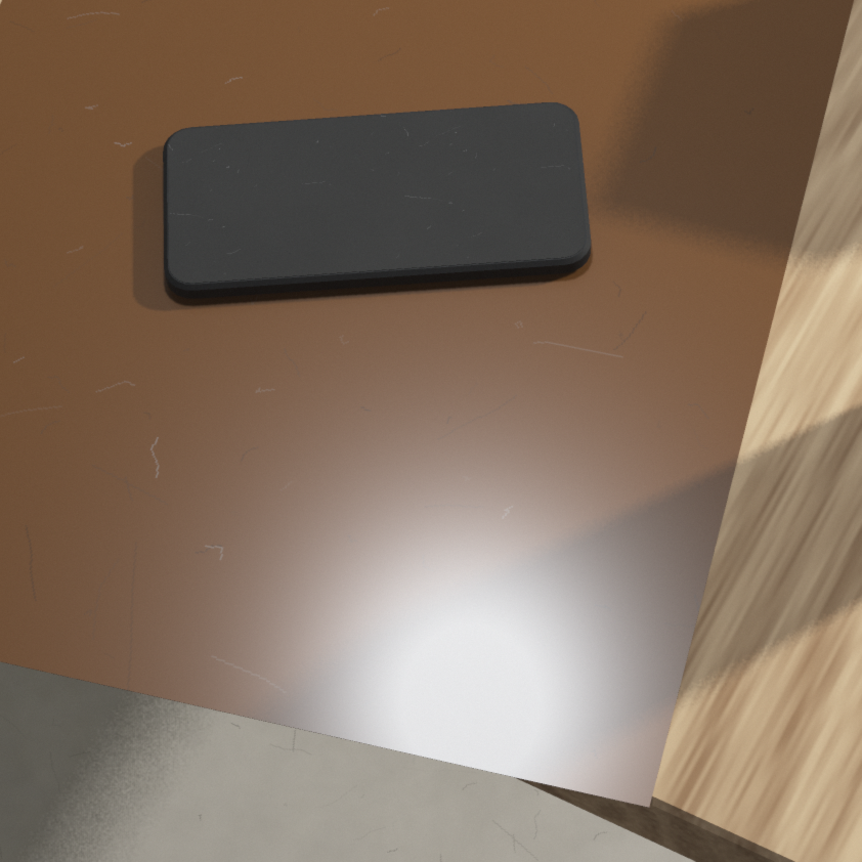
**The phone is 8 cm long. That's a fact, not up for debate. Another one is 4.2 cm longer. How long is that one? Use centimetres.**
12.2 cm

